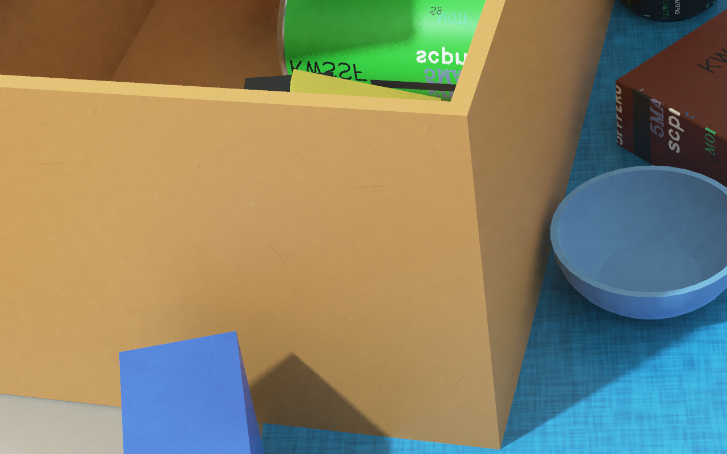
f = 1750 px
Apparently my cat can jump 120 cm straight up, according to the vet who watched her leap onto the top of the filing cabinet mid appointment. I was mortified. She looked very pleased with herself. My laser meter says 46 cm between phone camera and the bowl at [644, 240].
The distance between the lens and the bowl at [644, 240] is 46 cm.
